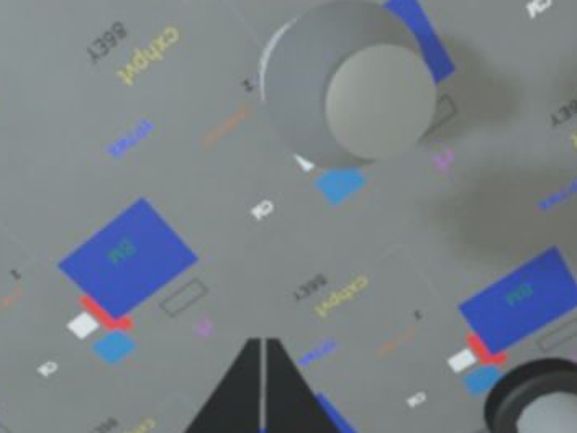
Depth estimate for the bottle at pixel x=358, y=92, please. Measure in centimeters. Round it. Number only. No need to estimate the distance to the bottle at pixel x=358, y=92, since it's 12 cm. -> 12
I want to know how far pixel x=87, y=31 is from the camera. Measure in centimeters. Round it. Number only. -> 25
